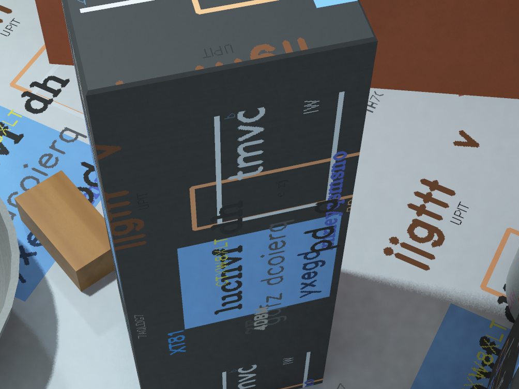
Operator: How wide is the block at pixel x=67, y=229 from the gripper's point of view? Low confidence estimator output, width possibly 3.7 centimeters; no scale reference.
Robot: about 2.7 centimeters
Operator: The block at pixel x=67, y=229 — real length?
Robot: about 4.9 centimeters
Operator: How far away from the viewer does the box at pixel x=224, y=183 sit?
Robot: about 27.1 centimeters
